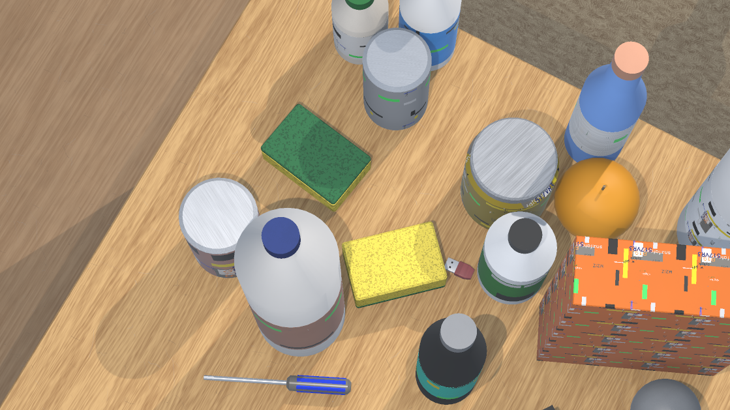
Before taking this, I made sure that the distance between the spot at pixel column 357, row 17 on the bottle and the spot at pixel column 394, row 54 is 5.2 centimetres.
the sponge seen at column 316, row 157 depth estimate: 122.2 centimetres
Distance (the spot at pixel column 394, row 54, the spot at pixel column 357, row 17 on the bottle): 5.2 centimetres
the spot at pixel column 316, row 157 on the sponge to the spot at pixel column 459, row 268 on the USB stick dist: 15.4 centimetres
